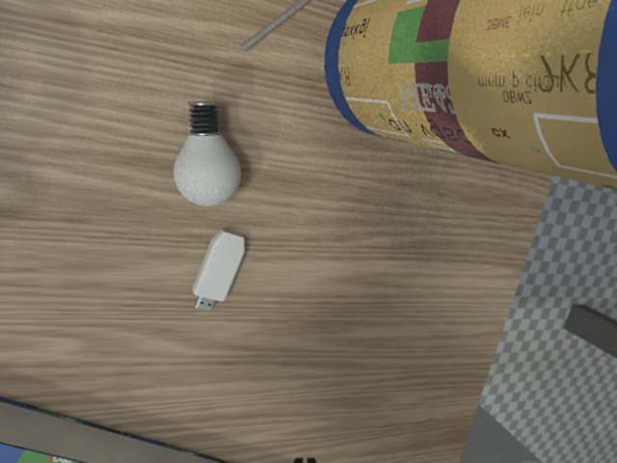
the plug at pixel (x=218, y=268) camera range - 19.7 cm
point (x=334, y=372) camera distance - 25 cm
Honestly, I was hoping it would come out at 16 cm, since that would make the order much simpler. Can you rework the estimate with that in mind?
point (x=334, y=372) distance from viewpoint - 25 cm
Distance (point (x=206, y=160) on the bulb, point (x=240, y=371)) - 11.6 cm
